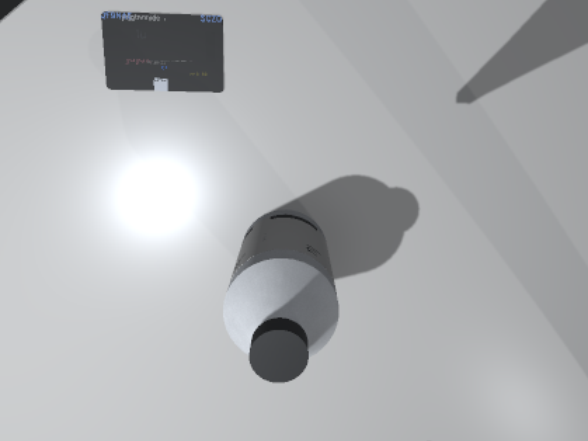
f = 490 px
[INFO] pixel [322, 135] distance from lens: 15 inches.
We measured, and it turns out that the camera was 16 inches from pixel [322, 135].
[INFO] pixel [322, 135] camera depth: 16 inches.
